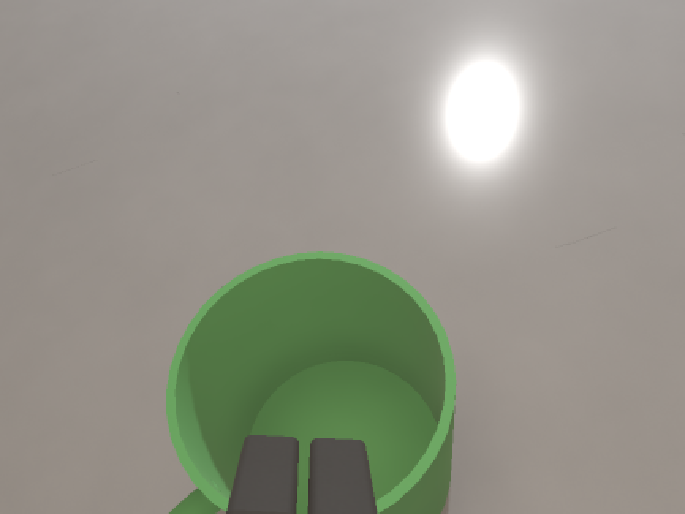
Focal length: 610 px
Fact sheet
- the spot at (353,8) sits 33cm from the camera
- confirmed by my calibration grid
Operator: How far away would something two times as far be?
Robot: 66cm
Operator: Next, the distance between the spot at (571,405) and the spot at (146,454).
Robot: ~14.3cm
